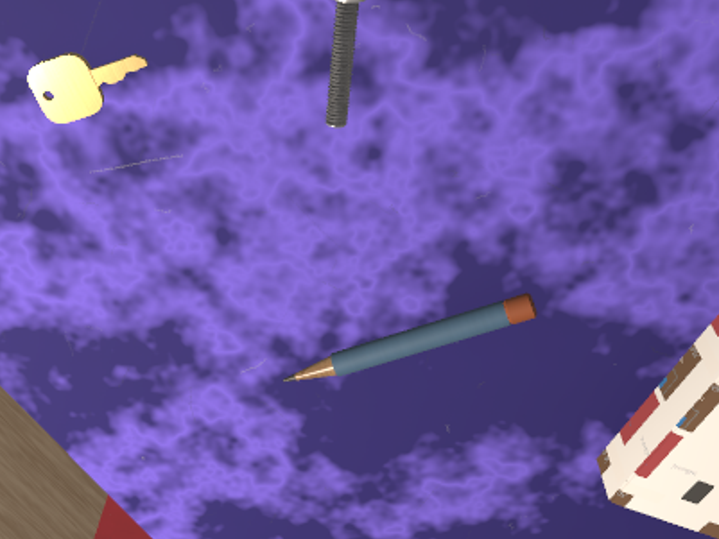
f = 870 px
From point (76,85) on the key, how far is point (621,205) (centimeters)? Approximately 20.8cm.
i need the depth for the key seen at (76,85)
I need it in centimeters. Approximately 30.6cm.
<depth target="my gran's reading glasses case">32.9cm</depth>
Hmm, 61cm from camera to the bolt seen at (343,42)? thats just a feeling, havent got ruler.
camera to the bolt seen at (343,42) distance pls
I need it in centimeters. Approximately 29.2cm.
